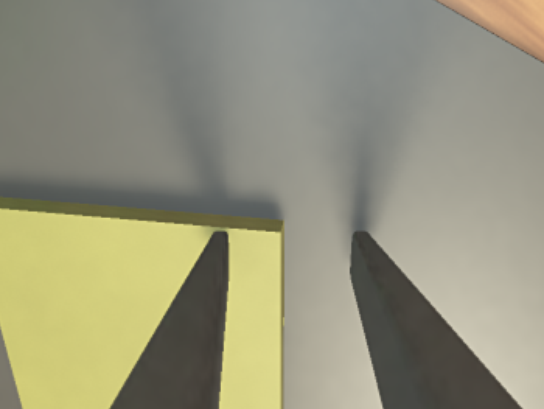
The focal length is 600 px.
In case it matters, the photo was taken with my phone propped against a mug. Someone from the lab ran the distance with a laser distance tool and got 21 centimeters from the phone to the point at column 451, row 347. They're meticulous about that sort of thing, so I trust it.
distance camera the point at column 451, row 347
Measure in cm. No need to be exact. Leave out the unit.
21
